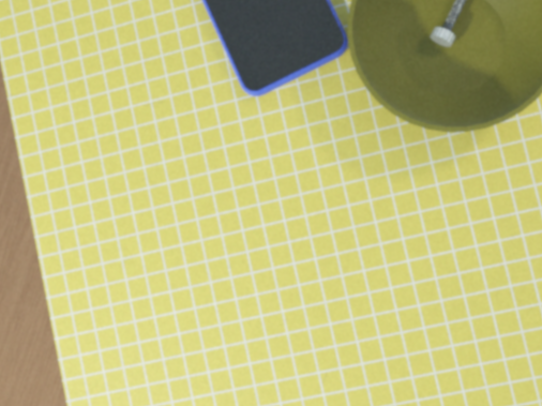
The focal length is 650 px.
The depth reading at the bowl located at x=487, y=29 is 408 mm.
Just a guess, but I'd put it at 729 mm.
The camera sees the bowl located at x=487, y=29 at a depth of 408 mm.
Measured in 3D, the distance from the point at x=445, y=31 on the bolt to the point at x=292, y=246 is 166 mm.
